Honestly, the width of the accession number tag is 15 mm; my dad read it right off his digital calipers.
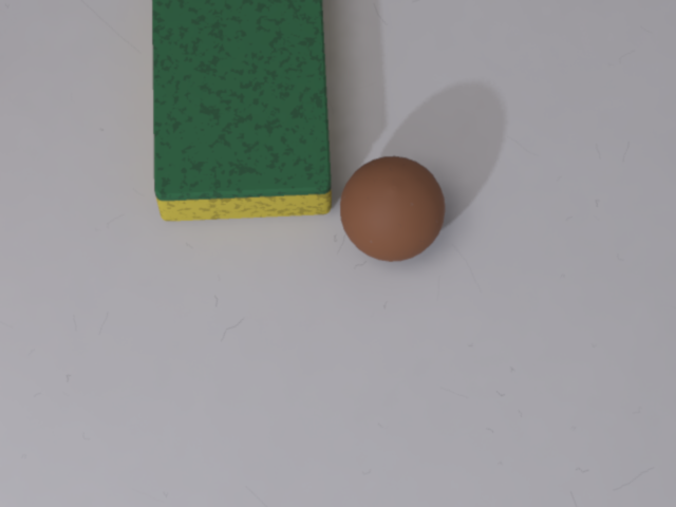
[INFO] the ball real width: 39 mm
